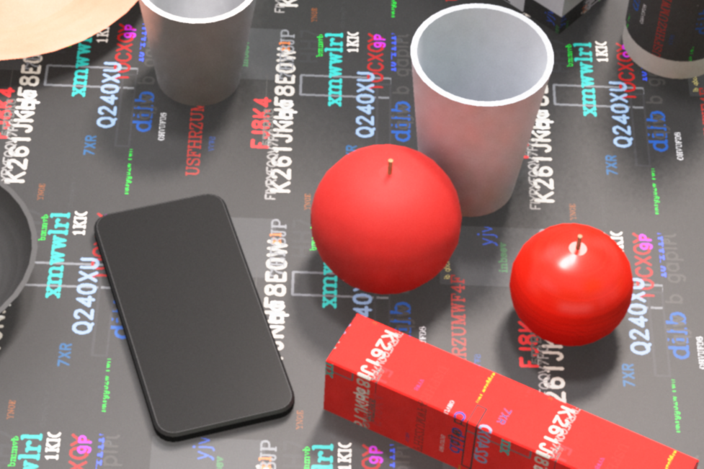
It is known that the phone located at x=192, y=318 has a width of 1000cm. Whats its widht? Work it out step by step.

1000cm can't be right, so I'll go by the picture.
Depth: about 124.6 cm
Edges: (125, 337), (259, 296)
Span in the image = sqrt((259 - 125)^2 + (337 - 296)^2) = 140 px
Focal length: about 2290 px
Actual span = depth * span in the image / focal length = 124.6 * 140 / 2290 = 7.6 cm
